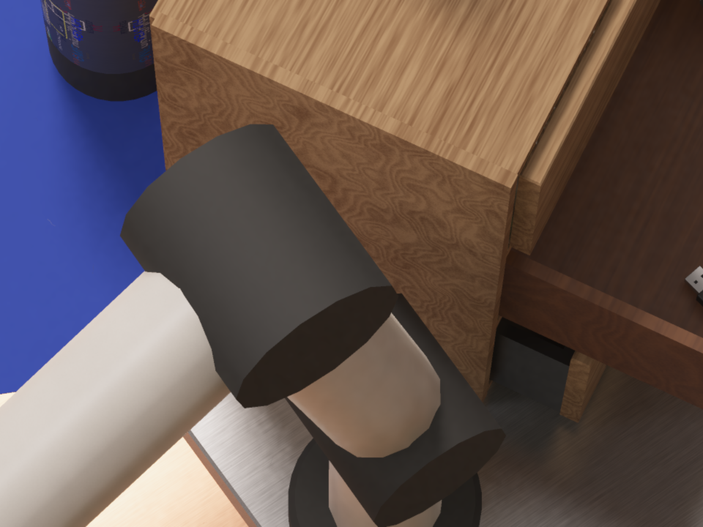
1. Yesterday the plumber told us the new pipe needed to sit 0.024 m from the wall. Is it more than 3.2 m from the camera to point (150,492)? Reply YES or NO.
NO
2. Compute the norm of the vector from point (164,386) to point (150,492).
1.2 m
